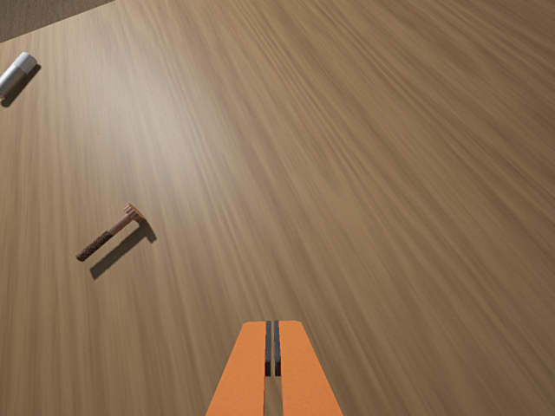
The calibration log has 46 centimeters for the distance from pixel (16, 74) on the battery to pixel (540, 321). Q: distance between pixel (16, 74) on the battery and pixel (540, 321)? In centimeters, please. 46 cm
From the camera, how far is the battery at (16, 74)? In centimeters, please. Depth: 27.1 cm.
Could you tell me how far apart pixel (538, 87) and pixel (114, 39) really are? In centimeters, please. Straight line: 39 cm.
